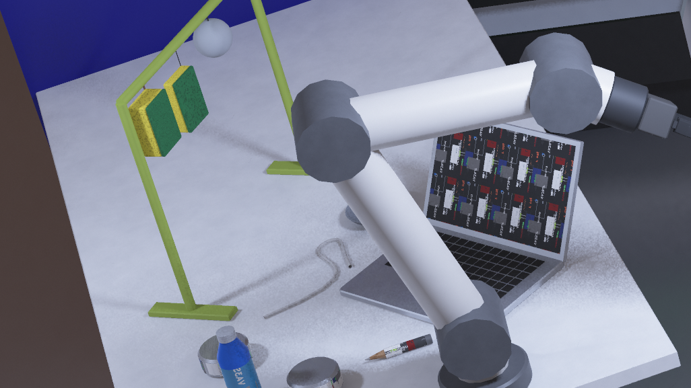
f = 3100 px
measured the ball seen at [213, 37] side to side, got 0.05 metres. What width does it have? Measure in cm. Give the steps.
Physical span = 5.0 cm (given)
No estimate is needed, so the answer is 5.0 cm.
